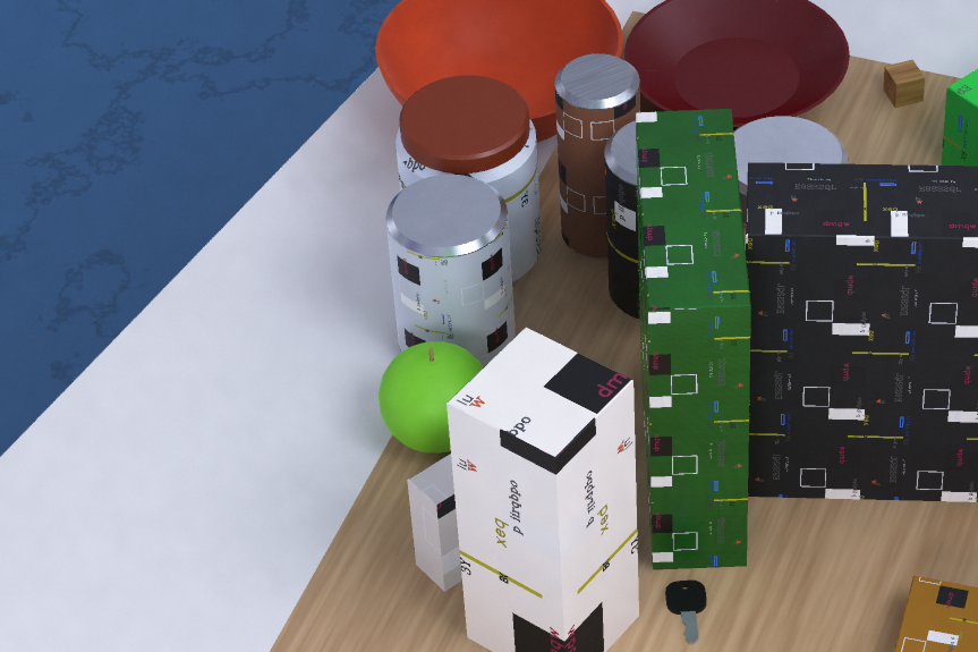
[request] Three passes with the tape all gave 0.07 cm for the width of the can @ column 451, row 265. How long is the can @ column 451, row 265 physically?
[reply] about 0.1 metres
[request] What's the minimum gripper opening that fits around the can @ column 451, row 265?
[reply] About 0.07 metres, going by the photo. Is 0.07 cm a typo?
